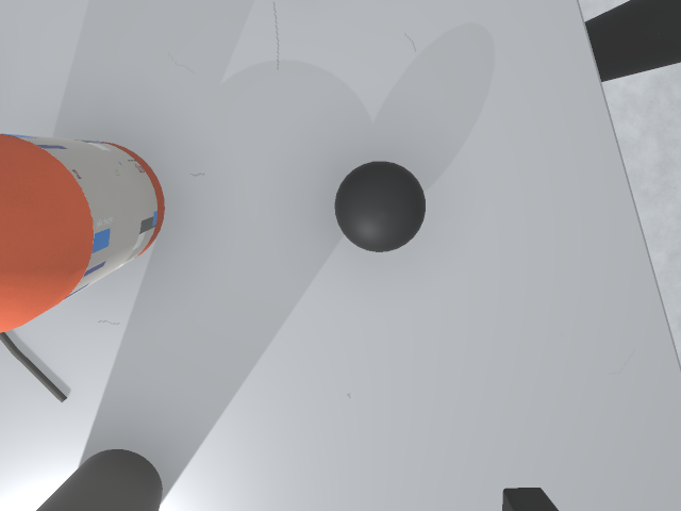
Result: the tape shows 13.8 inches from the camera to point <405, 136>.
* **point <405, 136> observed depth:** 13.8 inches
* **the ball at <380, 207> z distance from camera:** 12 inches
